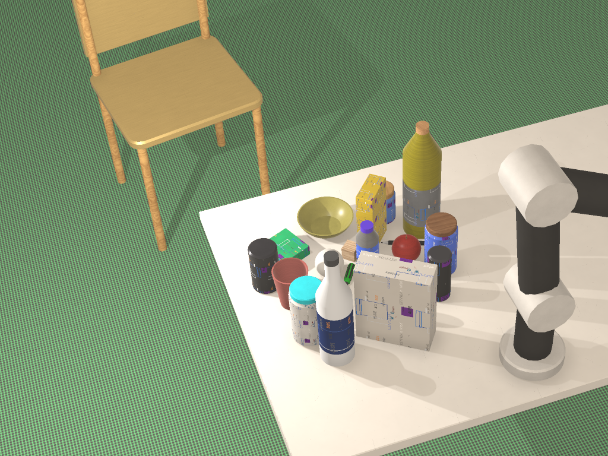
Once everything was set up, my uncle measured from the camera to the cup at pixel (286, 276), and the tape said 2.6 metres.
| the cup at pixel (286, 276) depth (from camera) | 2.6 metres |
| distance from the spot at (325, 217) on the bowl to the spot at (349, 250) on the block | 0.16 metres |
